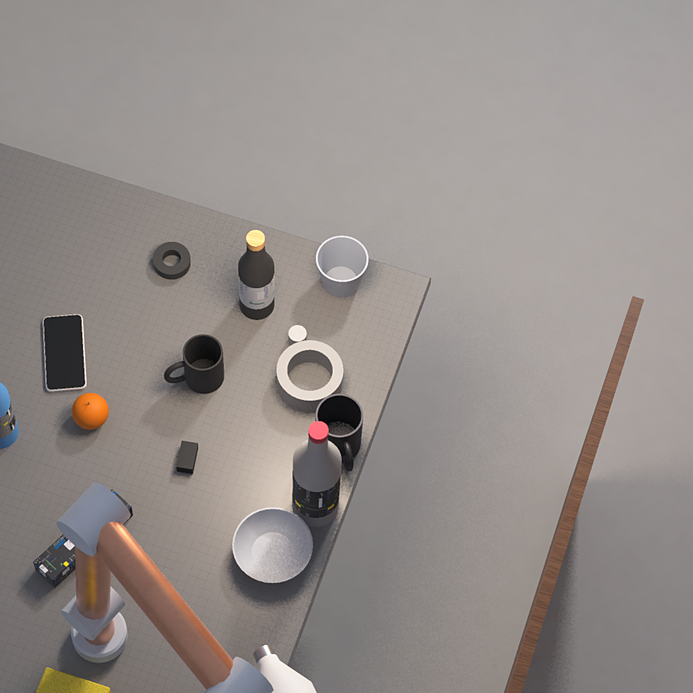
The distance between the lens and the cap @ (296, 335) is 3.43 m.
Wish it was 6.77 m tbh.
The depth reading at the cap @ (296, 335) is 3.43 m.
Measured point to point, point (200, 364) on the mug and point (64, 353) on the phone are 0.23 m apart.
